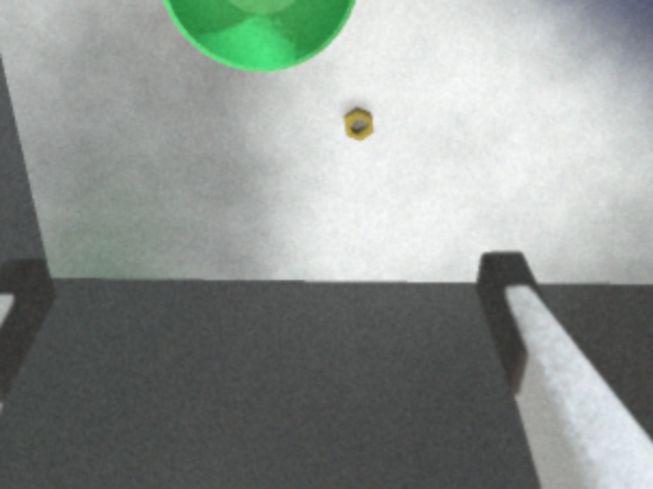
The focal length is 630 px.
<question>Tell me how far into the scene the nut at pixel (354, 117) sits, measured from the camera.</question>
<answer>42.3 centimeters</answer>
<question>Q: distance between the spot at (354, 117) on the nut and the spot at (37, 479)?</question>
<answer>161.2 centimeters</answer>
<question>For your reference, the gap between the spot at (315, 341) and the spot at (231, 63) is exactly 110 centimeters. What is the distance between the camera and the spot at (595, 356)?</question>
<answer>150.5 centimeters</answer>
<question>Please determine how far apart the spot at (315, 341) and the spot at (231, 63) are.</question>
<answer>110 centimeters</answer>
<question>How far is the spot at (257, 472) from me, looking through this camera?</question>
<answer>169.8 centimeters</answer>
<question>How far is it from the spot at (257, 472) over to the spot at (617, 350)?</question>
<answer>94.8 centimeters</answer>
